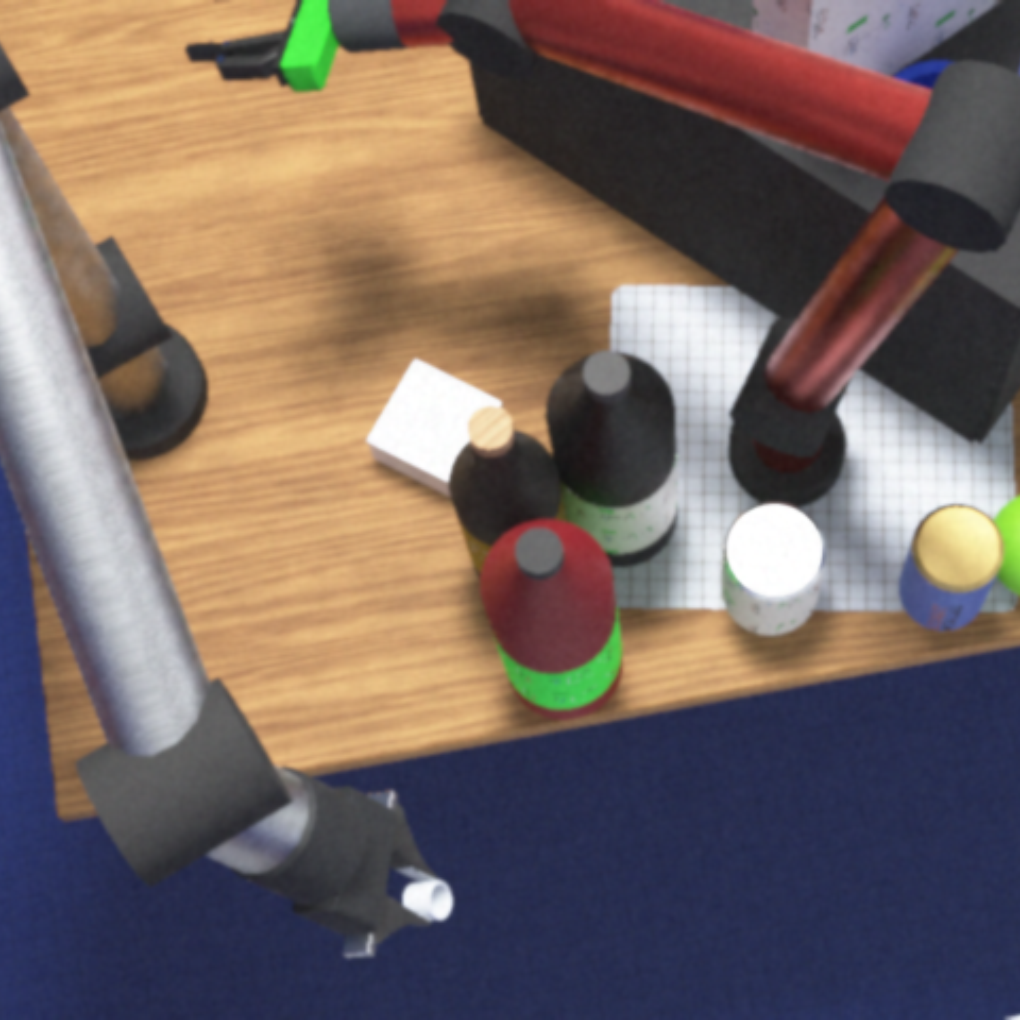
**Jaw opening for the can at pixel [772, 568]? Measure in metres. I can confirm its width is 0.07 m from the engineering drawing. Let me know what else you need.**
0.07 m.

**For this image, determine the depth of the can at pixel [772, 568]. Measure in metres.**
About 1.68 m.

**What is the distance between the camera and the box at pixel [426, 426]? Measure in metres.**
About 1.78 m.

